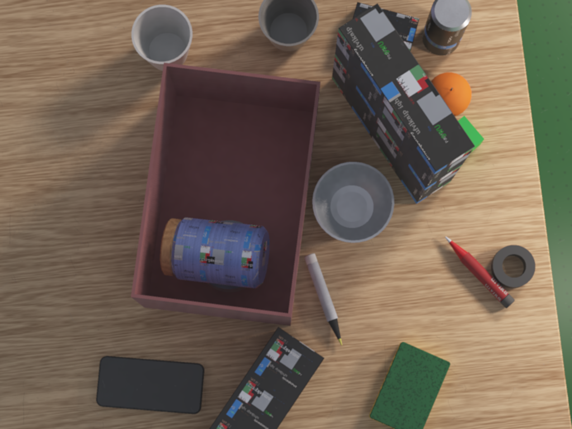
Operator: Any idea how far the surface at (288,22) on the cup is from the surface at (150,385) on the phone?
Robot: Around 0.53 metres, point to point.
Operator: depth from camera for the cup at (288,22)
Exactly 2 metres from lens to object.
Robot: The depth is 2 metres.
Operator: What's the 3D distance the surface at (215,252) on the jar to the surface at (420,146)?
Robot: Straight line: 0.3 metres.
